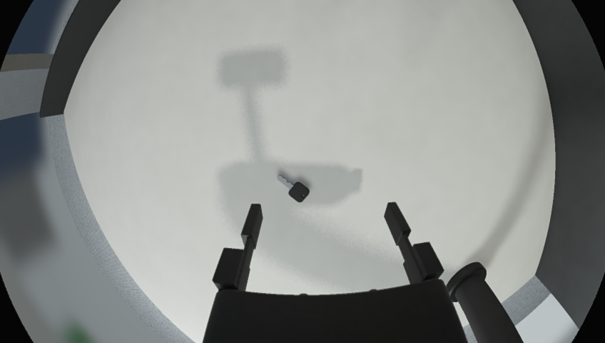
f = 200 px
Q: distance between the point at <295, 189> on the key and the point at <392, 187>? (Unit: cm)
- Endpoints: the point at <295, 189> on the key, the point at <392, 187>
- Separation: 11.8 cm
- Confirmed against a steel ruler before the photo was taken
11.8 cm.
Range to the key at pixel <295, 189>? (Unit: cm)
23.6 cm.
